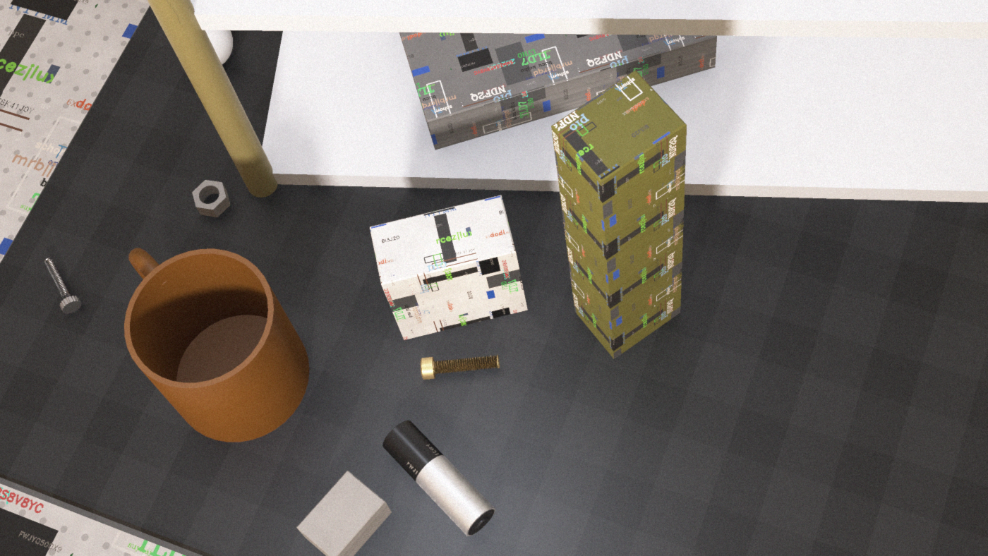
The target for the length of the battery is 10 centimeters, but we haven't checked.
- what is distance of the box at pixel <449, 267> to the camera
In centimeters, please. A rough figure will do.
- 75 centimeters.
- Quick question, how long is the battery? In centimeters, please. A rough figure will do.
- 7 centimeters.
